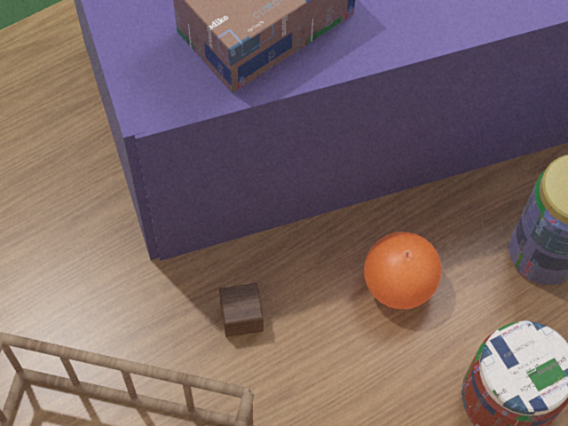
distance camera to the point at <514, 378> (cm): 95.7
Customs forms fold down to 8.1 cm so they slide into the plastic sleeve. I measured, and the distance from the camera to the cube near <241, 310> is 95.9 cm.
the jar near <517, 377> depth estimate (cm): 88.1
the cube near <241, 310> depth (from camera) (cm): 95.9
